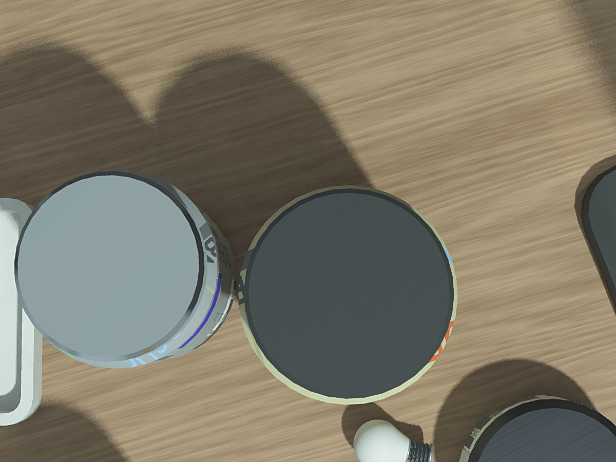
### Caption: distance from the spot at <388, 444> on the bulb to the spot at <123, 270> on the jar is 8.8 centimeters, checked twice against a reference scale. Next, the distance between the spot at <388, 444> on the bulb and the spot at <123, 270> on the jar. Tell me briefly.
8.8 centimeters

